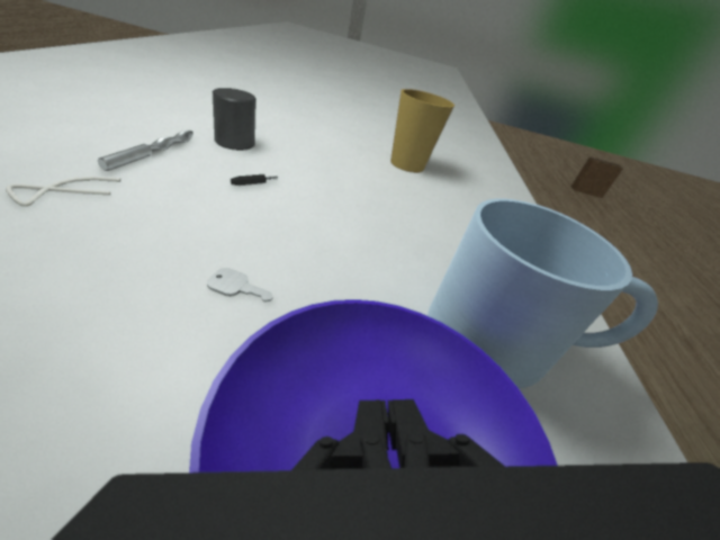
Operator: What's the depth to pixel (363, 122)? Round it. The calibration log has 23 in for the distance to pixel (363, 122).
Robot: 23 in
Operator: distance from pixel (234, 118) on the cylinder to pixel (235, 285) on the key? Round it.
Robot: 9 in
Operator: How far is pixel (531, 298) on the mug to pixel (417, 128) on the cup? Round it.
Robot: 12 in
